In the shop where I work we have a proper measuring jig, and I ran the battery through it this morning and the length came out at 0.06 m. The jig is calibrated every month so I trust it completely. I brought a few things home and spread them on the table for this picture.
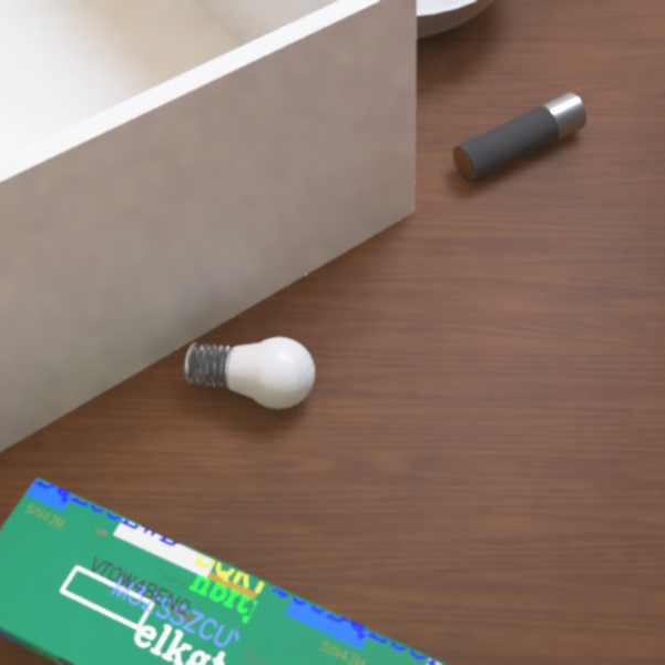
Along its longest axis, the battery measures 0.06 m.
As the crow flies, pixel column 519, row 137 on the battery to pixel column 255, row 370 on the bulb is 0.15 m.
